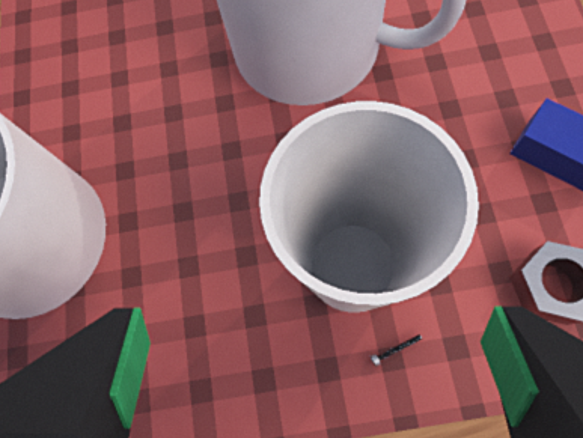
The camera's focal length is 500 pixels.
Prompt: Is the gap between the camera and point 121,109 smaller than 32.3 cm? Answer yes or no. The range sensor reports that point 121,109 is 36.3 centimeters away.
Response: no

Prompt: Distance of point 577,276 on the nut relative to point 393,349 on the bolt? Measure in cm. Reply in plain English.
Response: I get 11.5 cm.

